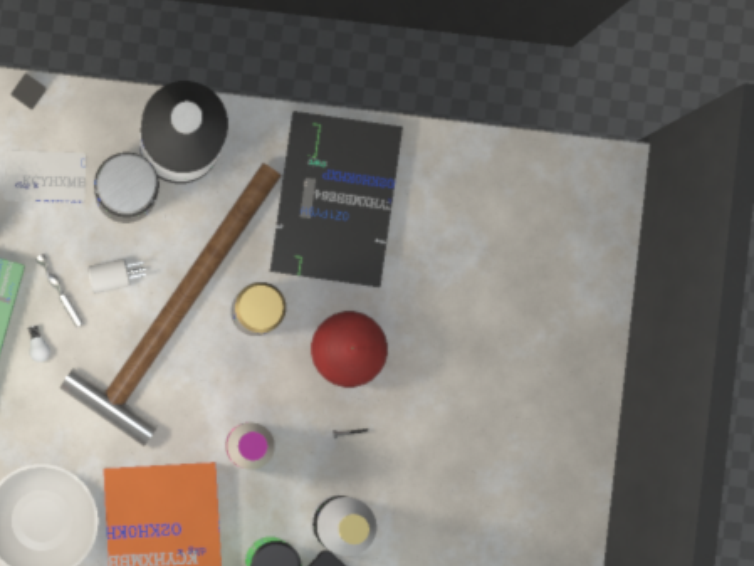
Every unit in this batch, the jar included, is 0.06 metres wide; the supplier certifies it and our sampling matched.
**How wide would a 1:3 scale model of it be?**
0.02 metres

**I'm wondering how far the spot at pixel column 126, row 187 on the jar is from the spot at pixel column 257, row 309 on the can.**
0.17 metres

